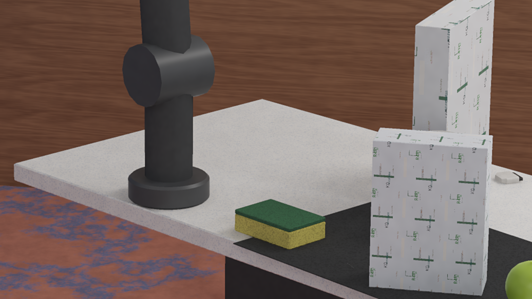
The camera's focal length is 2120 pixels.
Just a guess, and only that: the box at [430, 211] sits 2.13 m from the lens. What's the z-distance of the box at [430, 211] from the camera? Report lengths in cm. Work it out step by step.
True size ≈ 15.3 cm
Endpoints: (371, 209), (489, 214)
Apparent size = √((489 − 371)² + (214 − 209)²) = 118 px
Distance from the camera = focal length × true size / apparent size = 2120 × 15.3 / 118 = 274.9 cm
